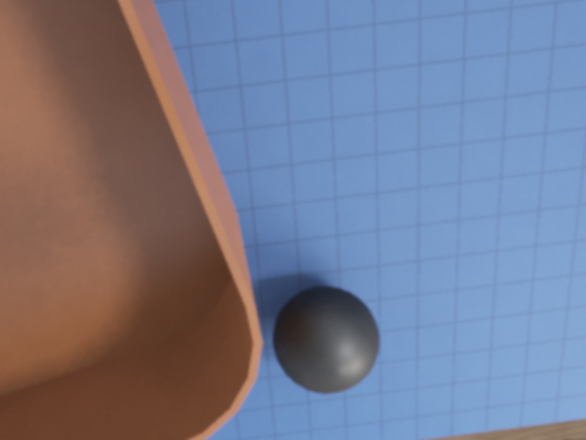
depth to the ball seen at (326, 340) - 25 cm
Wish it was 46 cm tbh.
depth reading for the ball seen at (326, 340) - 25 cm
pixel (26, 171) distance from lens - 24 cm
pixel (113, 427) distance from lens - 24 cm
